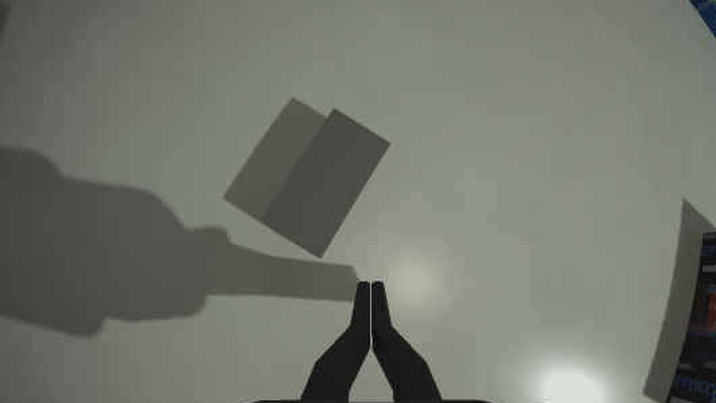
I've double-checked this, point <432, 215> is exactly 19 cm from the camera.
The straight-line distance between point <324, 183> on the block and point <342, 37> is 9 cm.
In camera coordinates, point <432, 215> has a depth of 19 cm.
